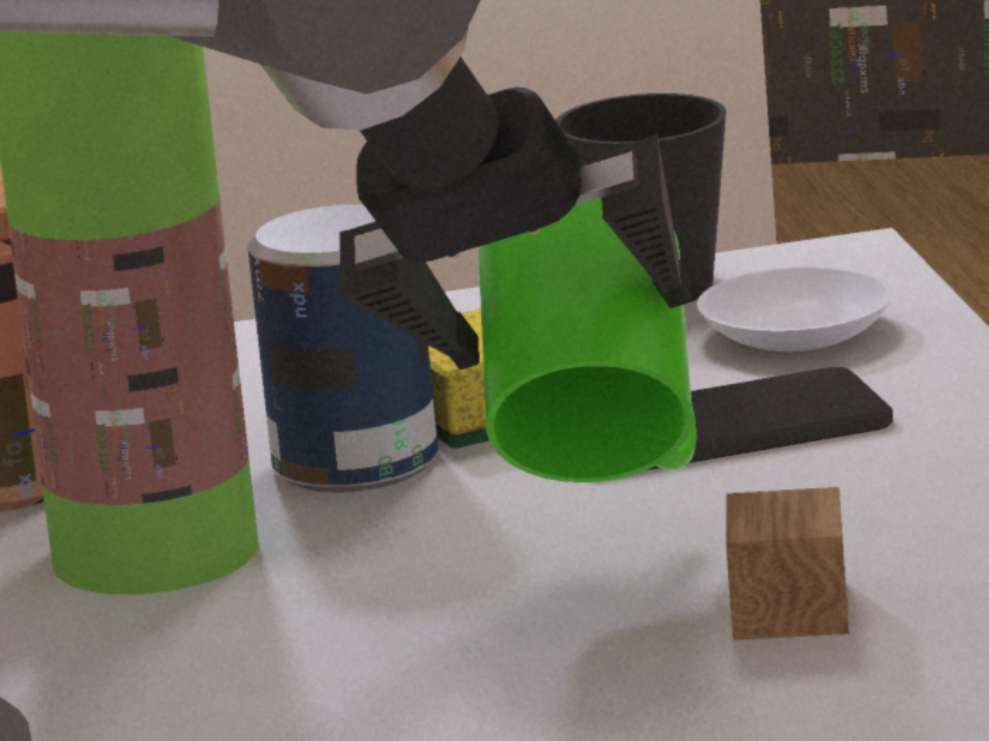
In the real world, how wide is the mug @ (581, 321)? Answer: 8 cm
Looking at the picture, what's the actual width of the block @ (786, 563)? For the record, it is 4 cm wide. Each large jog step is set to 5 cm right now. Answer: 4 cm
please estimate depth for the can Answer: 167 cm
